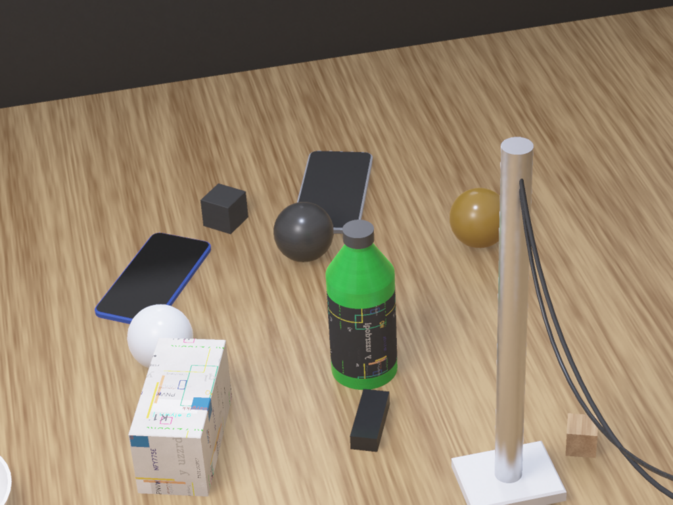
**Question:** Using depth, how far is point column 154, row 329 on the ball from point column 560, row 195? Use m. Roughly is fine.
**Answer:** 0.5 m

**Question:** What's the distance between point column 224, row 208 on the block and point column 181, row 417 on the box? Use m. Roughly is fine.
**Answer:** 0.4 m

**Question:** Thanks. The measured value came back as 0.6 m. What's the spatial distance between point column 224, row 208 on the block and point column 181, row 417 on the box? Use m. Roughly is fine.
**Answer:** 0.6 m

